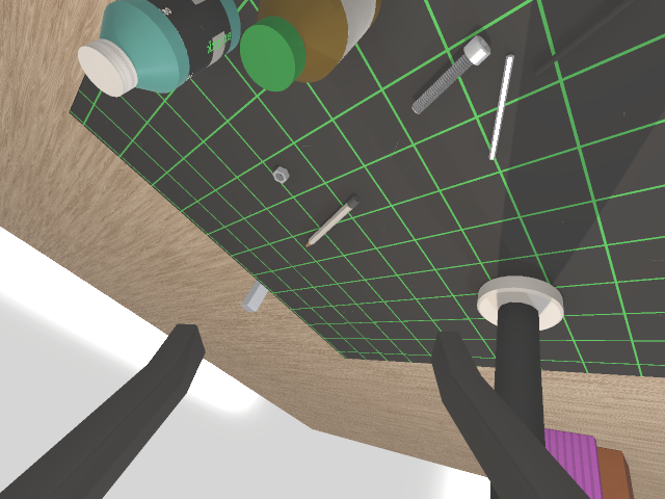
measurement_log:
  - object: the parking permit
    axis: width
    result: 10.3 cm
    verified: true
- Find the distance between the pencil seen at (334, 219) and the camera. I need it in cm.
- About 39.6 cm
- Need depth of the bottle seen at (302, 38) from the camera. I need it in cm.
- About 15.9 cm
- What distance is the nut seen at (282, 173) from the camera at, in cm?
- About 37 cm
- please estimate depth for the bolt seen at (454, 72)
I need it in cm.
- About 23 cm
